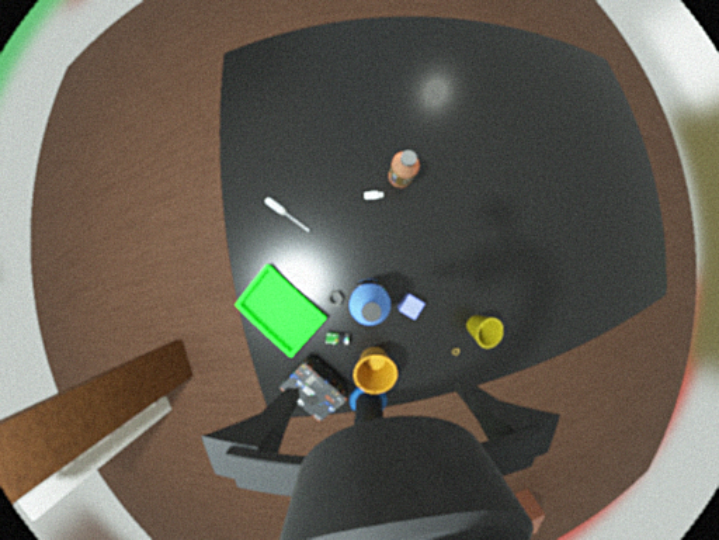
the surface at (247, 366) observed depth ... 141.4 centimeters
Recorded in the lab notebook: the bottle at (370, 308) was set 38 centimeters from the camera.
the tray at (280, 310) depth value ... 59 centimeters
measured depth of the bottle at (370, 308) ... 38 centimeters
